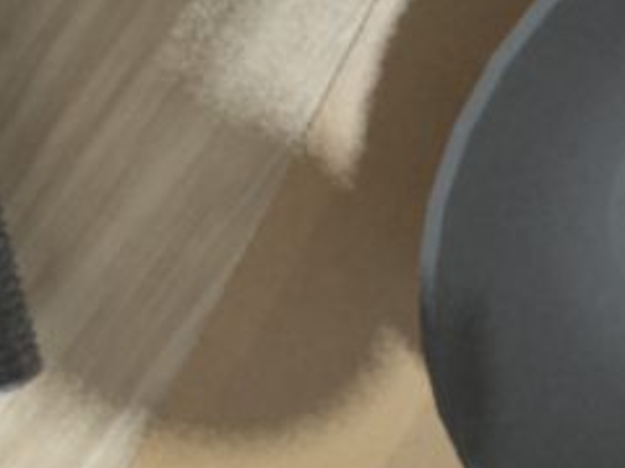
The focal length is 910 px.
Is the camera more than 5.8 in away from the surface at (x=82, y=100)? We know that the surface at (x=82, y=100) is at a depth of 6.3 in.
Yes
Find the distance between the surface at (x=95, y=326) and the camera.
That's 6.9 in.
